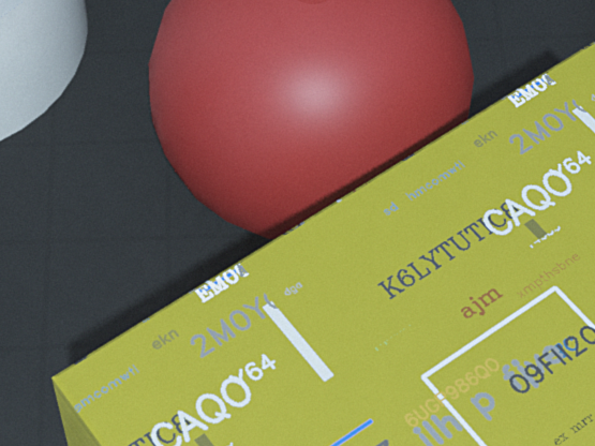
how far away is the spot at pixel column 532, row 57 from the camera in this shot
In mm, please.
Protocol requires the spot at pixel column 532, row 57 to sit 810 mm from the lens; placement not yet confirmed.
400
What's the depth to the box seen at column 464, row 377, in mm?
273
